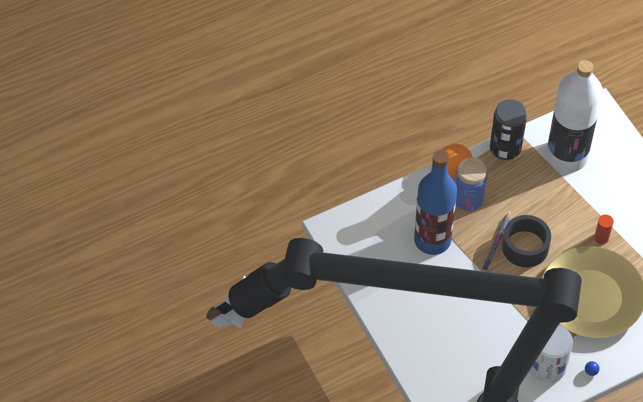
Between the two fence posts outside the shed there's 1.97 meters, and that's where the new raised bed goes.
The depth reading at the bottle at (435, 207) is 3.4 meters.
